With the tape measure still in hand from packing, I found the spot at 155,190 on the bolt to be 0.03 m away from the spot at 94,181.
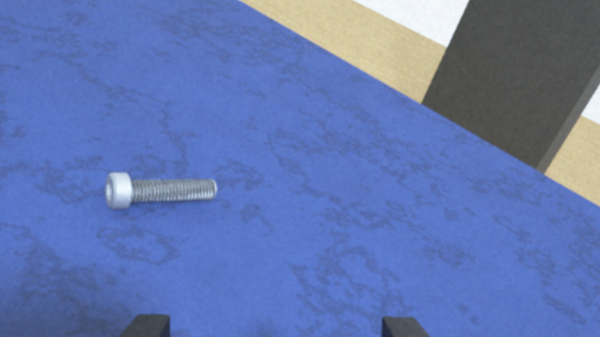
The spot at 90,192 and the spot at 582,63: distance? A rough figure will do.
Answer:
About 2.05 m
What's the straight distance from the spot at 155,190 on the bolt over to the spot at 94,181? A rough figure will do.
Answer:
0.03 m
